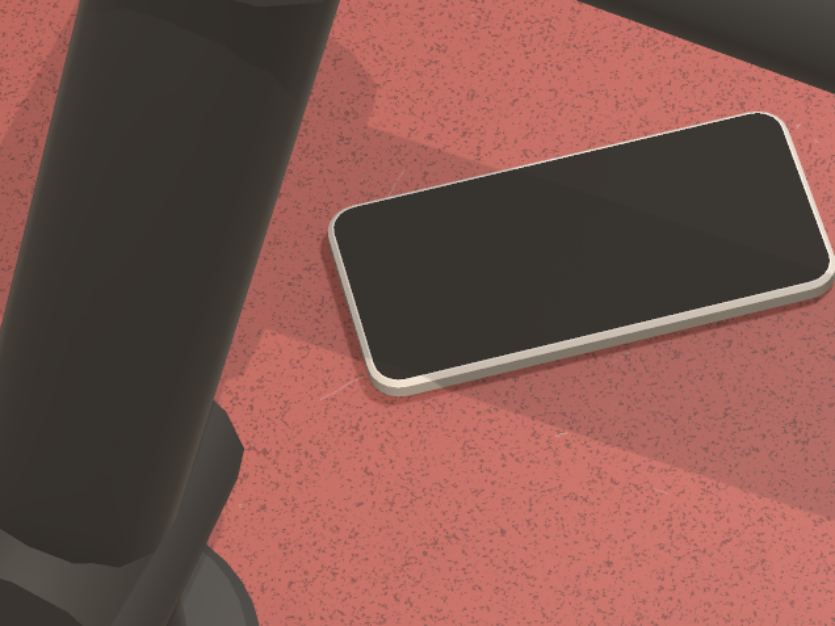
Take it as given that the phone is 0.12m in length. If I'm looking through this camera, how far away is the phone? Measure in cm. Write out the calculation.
Physical span: about 12.0 cm, as given
Endpoints: (348, 308), (812, 196)
Span in the image = sqrt((812 - 348)^2 + (308 - 196)^2) = 477 px
Focal length: about 5400 px
Depth = focal length * physical span / span in the image = 5400 * 12.0 / 477 = 135.8 cm
